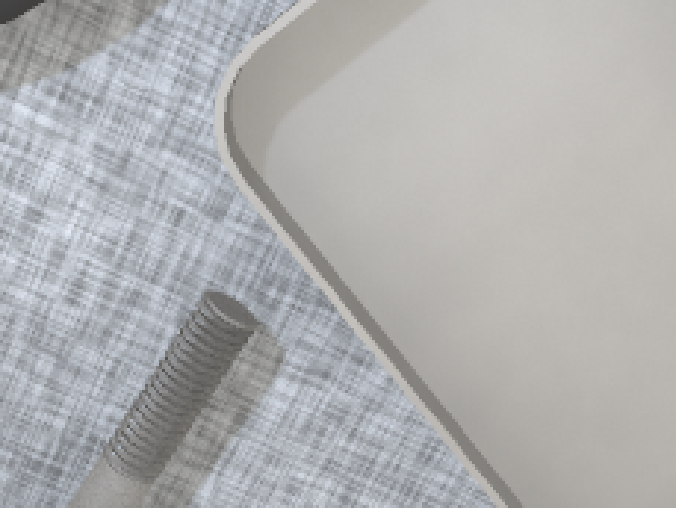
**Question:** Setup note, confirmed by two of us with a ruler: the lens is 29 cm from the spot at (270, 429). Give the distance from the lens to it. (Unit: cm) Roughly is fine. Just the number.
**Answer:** 29

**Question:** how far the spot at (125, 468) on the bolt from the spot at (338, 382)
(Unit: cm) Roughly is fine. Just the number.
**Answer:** 6

